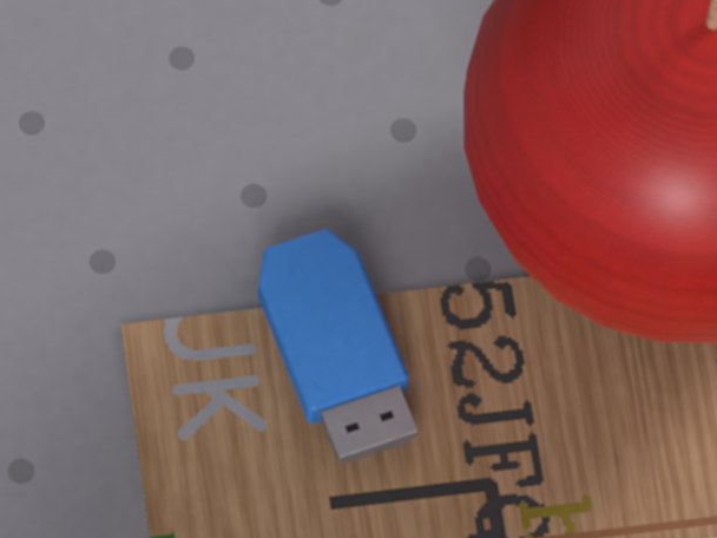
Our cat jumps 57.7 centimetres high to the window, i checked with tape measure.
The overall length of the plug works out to 4 centimetres.
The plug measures 1.8 centimetres across.
